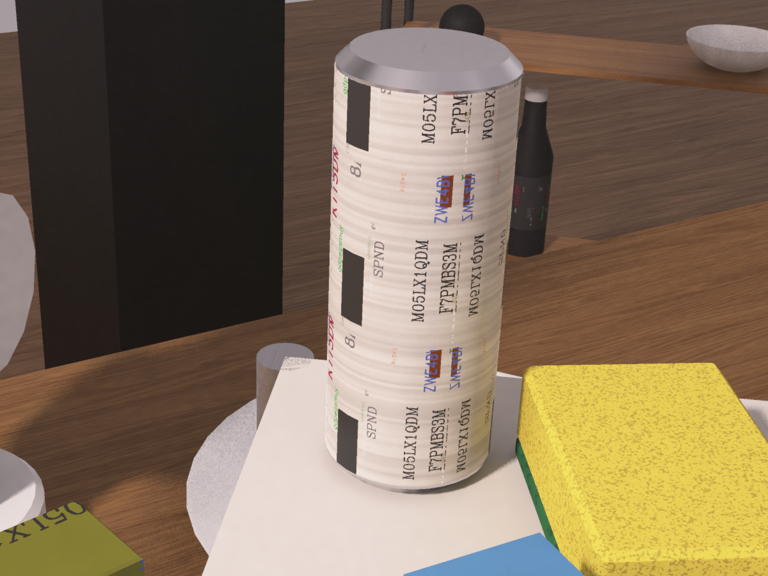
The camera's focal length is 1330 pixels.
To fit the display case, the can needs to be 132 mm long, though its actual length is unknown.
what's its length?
About 139 mm

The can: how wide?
About 52 mm

